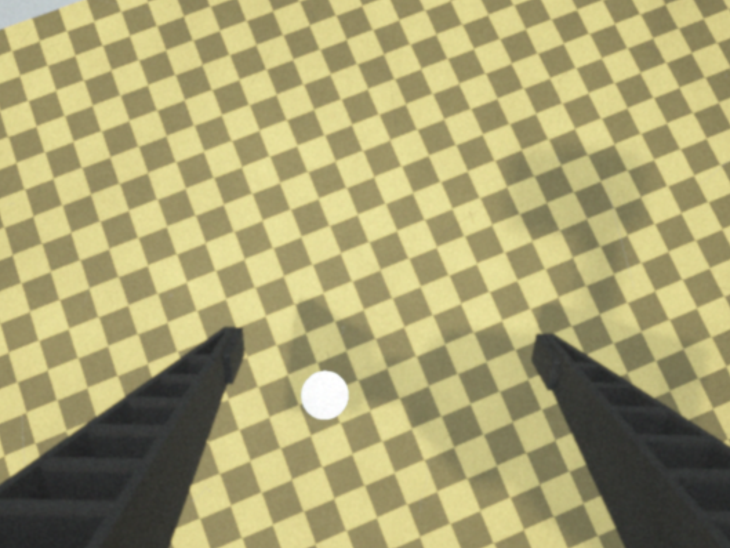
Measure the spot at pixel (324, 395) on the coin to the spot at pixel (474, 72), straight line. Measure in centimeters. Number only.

15.9

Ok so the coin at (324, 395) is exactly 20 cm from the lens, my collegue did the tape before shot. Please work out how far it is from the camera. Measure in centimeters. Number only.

20

